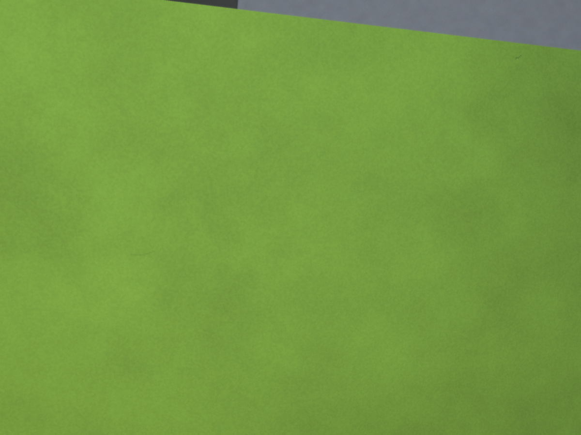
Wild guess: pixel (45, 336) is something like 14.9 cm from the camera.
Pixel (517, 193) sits 19.1 cm from the camera.
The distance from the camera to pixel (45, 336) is 16.7 cm.
